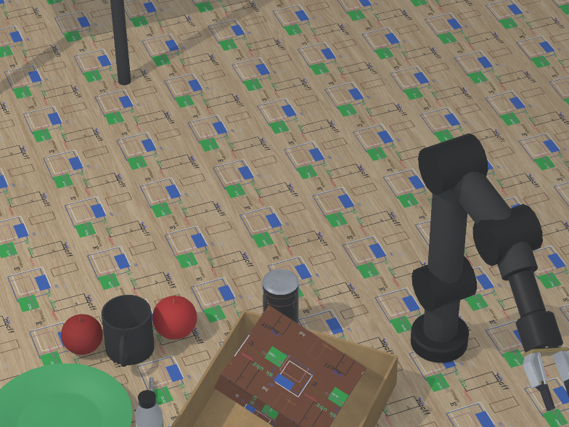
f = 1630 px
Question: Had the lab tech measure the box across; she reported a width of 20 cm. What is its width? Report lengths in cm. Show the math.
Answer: Physical size: about 20.0 cm (given)
Answer: 20.0 cm
